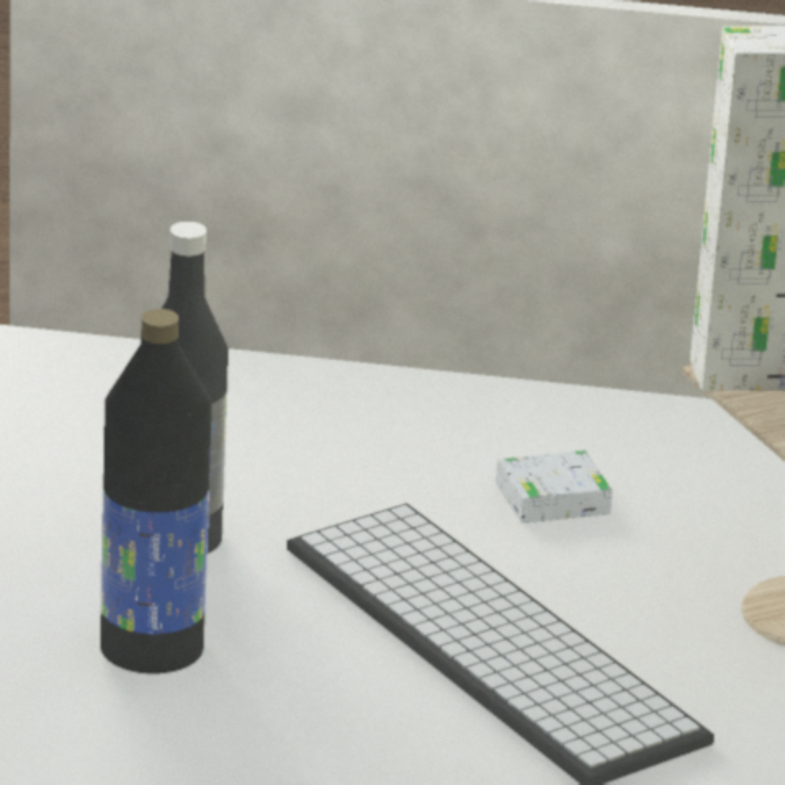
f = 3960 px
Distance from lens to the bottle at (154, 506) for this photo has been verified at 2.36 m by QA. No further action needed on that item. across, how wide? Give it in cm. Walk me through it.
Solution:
Distance = 236.0 cm (from the question)
Edge pixels: (103, 490), (208, 492)
Span in pixels = sqrt((208 - 103)^2 + (492 - 490)^2) = 105 px
True span = distance * span in pixels / focal length = 236.0 * 105 / 3960 = 6.3 cm
